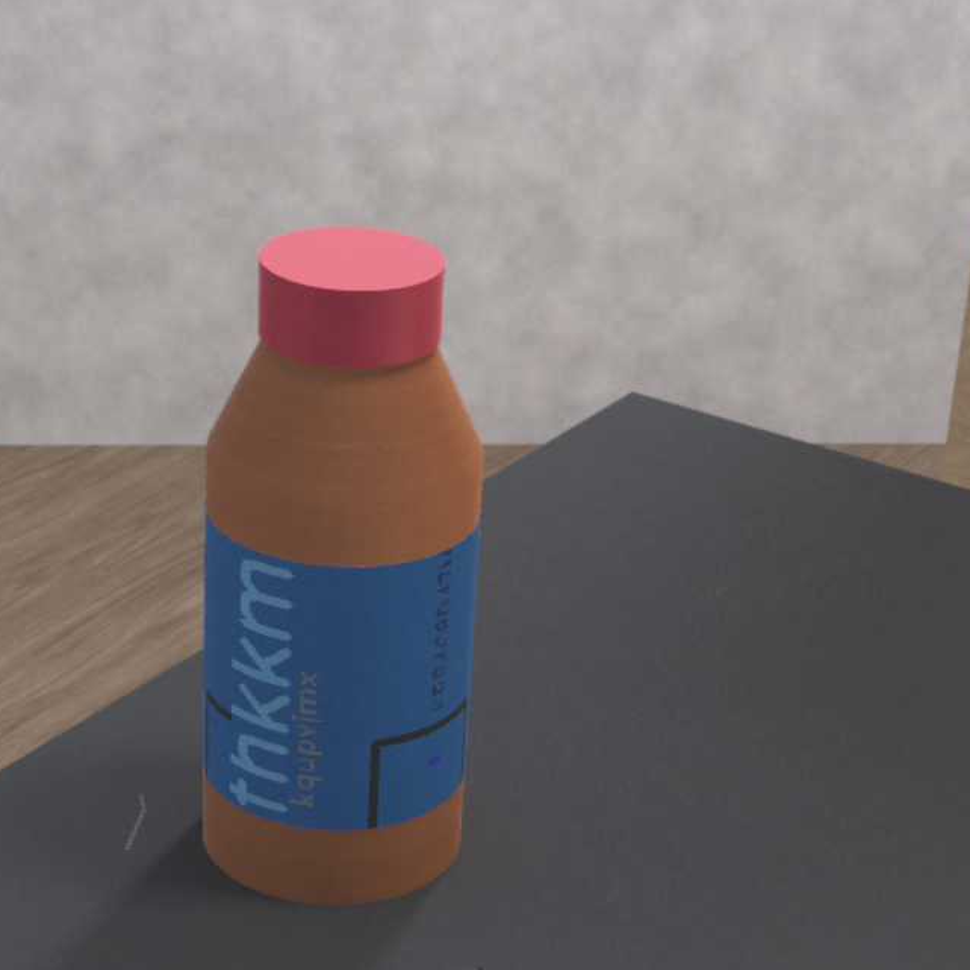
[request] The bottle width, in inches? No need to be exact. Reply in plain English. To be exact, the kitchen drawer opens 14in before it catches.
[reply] The bottle has a width of 2in.
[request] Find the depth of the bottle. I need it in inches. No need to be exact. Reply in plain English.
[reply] Along the camera's viewing axis, the bottle is 17in out.
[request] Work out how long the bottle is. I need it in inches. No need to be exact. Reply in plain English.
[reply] The longest visible dimension of the bottle is 5in.
